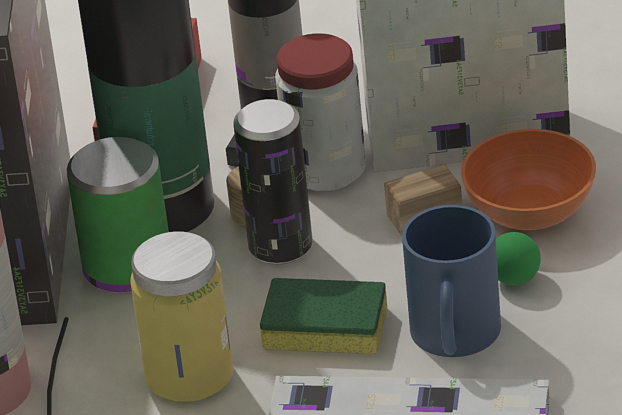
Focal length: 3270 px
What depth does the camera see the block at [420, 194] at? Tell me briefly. Around 267 cm.
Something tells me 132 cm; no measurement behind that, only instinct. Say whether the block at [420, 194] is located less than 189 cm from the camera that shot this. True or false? false
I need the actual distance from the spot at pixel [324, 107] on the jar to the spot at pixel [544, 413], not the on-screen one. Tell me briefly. About 36 cm apart.
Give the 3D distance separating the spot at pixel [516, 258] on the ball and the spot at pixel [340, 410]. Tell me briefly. My estimate is 21 cm.
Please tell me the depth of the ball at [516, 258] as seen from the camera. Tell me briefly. The ball at [516, 258] sits about 260 cm away.
